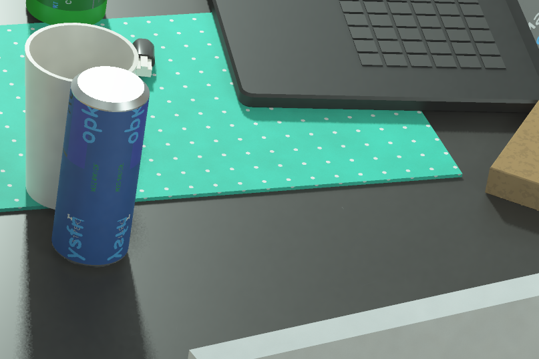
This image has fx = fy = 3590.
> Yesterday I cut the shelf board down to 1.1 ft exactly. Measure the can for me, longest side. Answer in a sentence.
It's 0.5 ft long.
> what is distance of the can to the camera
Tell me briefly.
7.9 ft from the camera.
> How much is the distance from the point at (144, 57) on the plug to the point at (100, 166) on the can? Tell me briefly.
Just about 0.9 ft.
